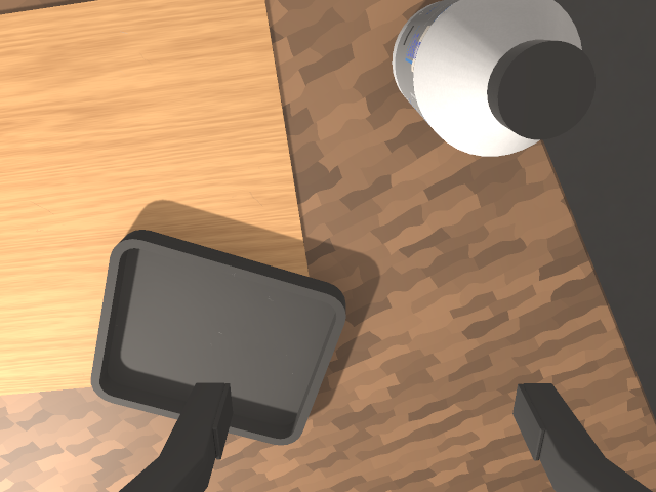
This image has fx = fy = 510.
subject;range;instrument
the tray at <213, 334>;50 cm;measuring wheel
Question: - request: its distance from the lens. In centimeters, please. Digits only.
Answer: 50

